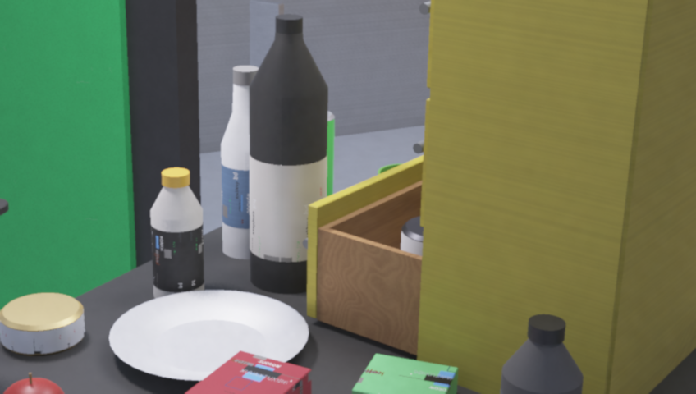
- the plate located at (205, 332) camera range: 1252 mm
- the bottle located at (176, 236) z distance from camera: 1294 mm
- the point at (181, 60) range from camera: 2363 mm
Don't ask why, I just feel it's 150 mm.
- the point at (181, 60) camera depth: 2363 mm
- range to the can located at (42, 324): 1191 mm
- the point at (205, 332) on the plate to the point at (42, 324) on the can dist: 169 mm
